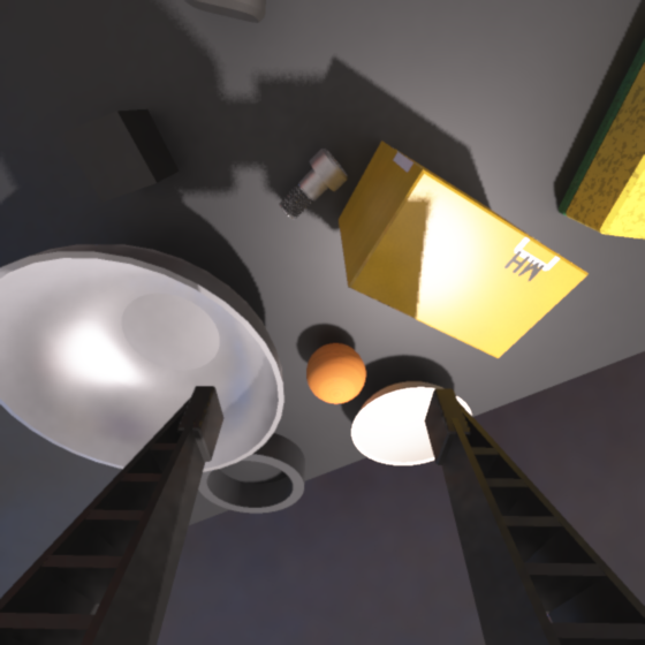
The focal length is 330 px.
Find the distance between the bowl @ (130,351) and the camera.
9.1 inches.

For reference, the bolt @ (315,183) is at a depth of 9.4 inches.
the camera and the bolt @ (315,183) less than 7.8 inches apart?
Nope.

